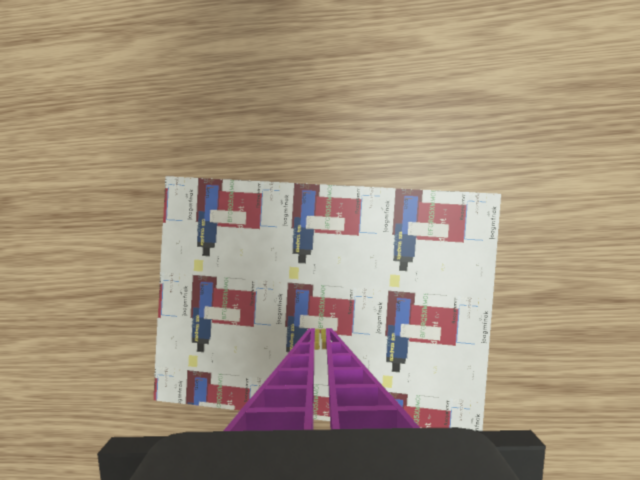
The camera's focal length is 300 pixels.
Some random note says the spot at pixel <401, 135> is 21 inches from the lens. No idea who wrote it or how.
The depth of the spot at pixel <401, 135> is 10.2 inches.
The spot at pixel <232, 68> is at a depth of 10.7 inches.
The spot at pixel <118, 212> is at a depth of 11.1 inches.
